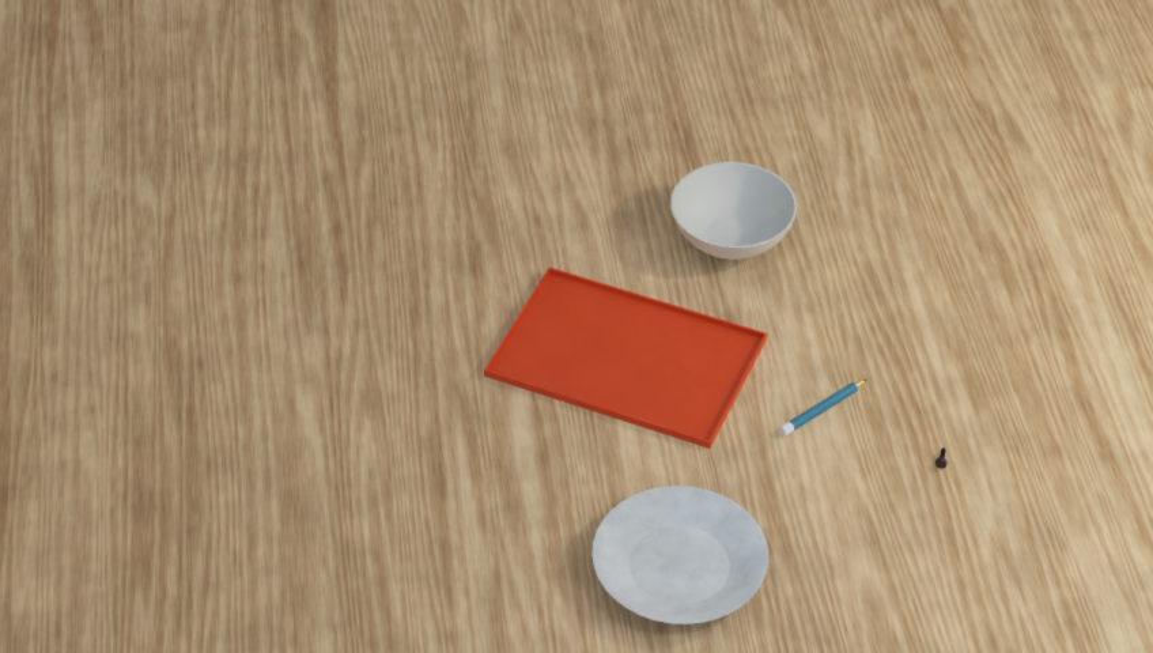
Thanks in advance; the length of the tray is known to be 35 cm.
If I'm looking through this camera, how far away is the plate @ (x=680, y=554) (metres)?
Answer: 3.07 metres.
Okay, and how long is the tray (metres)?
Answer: 0.35 metres.
